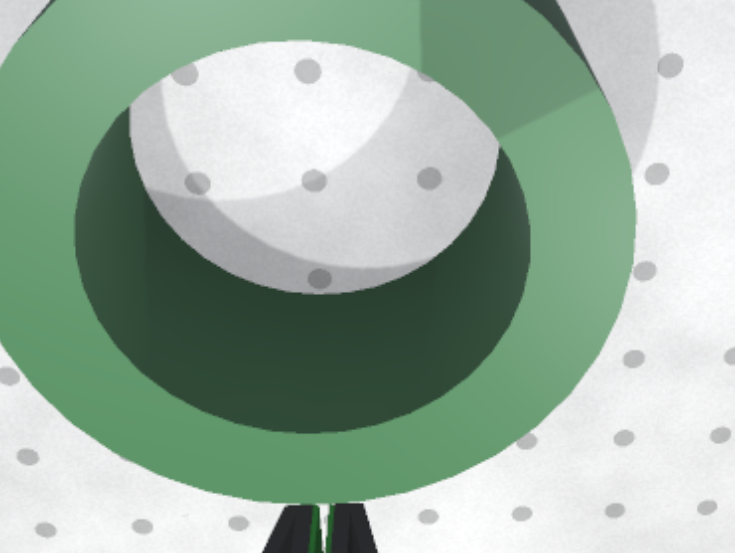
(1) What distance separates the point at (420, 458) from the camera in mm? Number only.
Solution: 204
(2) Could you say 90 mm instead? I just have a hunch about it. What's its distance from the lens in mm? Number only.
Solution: 204
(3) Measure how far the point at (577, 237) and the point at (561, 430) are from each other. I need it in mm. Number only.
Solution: 96
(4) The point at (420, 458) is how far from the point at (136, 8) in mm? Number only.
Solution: 97
